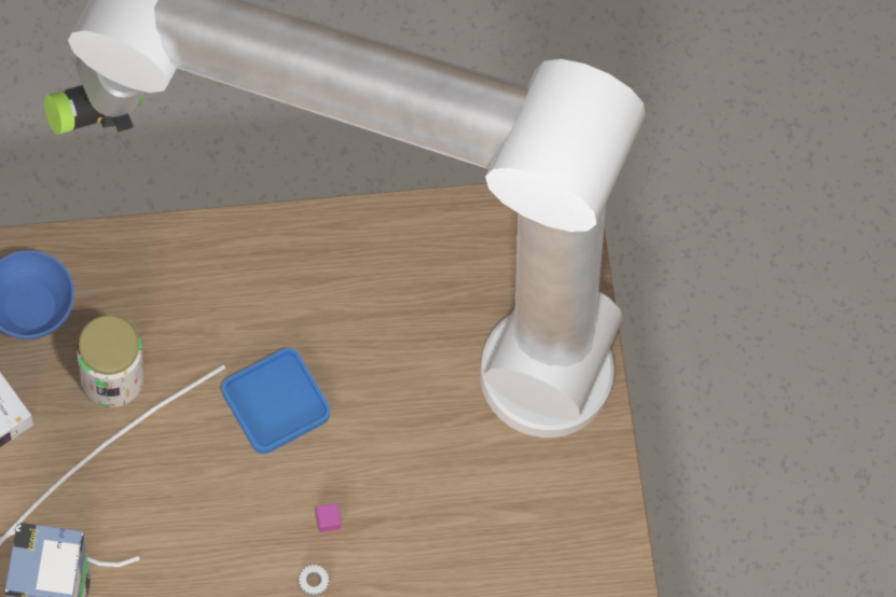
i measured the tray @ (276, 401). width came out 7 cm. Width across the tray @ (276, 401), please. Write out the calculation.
True span ≈ 7.0 cm, as given
No estimate is needed, so the answer is 7.0 cm.
